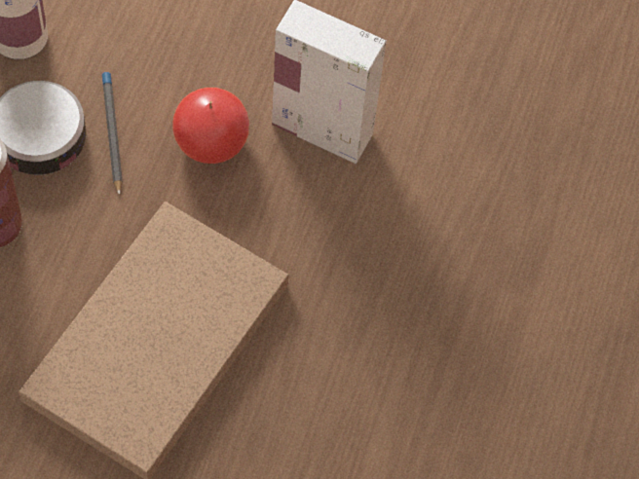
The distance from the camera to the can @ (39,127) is 1.6m.
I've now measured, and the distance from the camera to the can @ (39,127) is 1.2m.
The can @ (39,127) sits 1.2m from the camera.
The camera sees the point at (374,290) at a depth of 1.2m.
